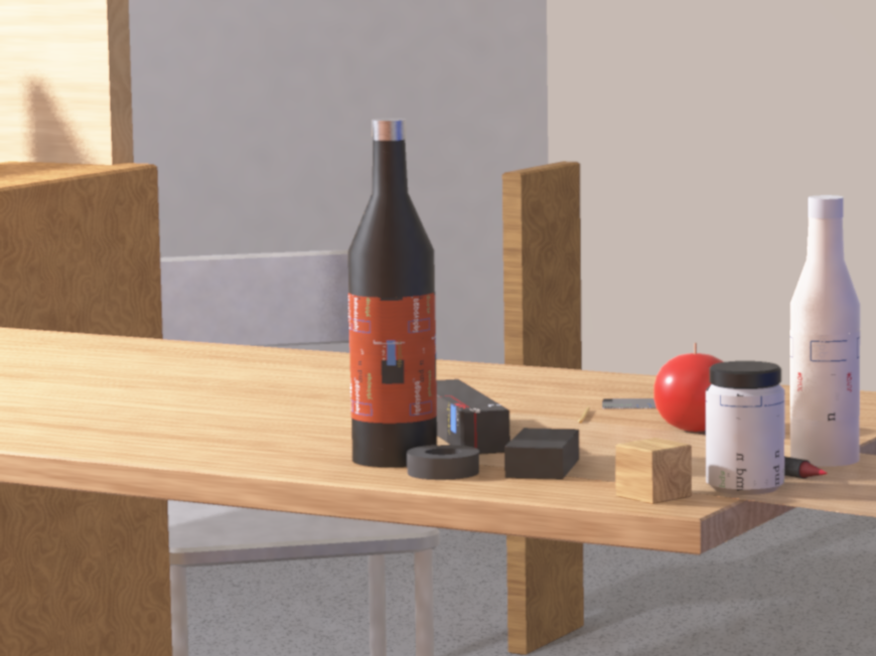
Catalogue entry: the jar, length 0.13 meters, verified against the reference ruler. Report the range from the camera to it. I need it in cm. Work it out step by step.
Real span ≈ 13.0 cm (as stated)
Opposite edges: (745, 361), (745, 494)
Span in the image = 494 - 361 = 133 px
Focal length ≈ 2990 px
Distance from the camera = focal length · real span / span in the image = 2990 · 13.0 / 133 = 292.3 cm
